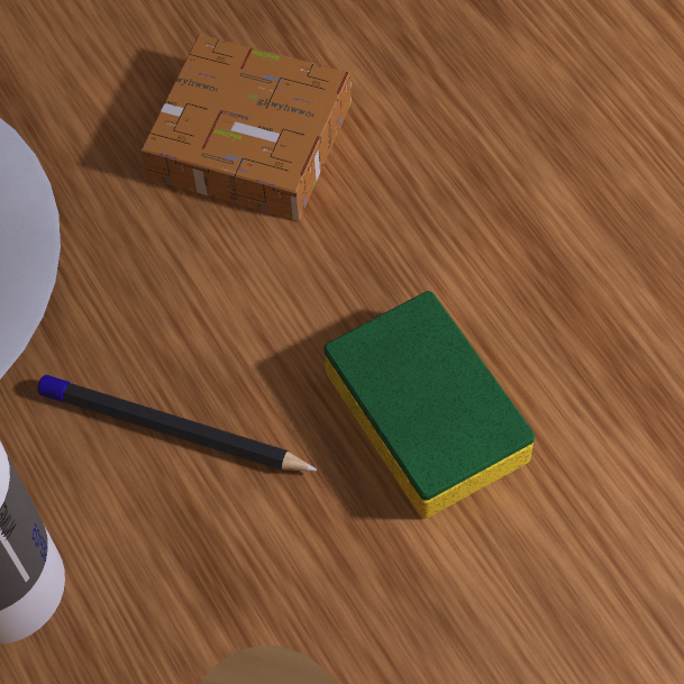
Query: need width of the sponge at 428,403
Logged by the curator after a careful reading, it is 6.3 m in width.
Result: That 6.3 m doesn't fit this picture. I'd estimate 6.3 cm.
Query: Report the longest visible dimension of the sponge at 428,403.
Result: 9.5 cm.
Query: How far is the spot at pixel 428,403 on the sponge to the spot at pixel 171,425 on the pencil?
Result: 12.2 cm.
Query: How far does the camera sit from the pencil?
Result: 73.3 cm.
